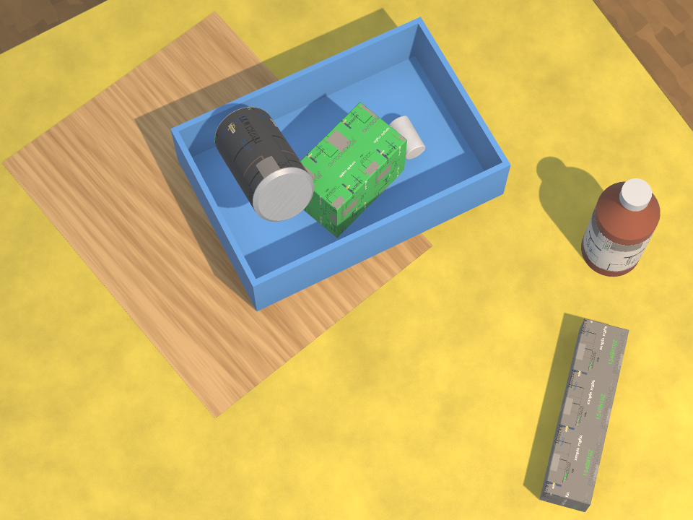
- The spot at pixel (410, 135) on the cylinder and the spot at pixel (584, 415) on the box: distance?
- 0.36 m
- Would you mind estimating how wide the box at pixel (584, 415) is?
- 0.05 m
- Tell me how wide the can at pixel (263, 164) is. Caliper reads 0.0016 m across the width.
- 0.0016 m can't be right. It looks like about 0.07 m.
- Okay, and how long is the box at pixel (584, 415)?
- 0.19 m
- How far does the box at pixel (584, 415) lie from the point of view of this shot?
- 1.5 m
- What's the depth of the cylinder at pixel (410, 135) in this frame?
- 1.63 m
